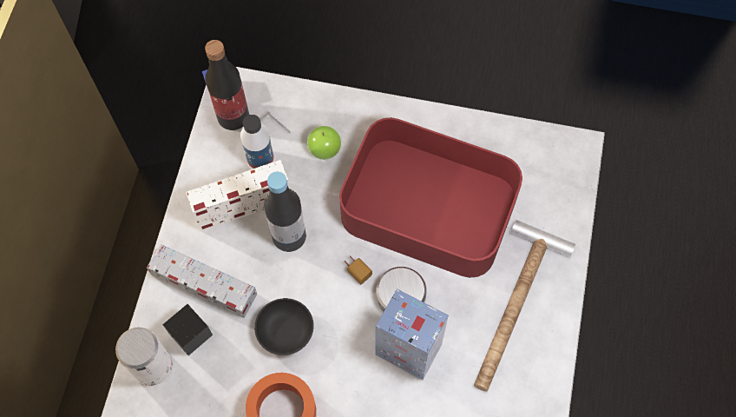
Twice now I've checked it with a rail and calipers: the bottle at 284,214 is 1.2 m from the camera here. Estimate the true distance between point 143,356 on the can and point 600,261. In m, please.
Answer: 0.95 m
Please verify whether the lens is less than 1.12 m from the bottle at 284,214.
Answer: no
